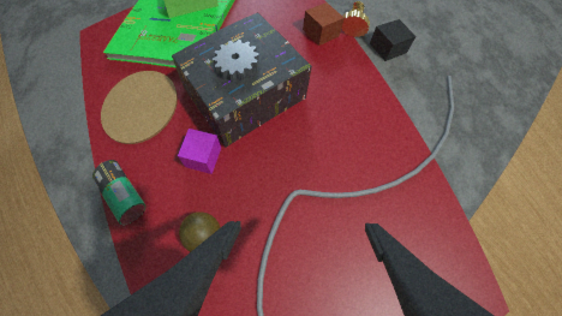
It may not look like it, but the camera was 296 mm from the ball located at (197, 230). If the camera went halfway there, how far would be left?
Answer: It works out to 148 mm.
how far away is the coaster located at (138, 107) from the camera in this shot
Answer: The depth is 393 mm.
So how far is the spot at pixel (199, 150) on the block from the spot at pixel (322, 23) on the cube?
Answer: It comes to 241 mm.
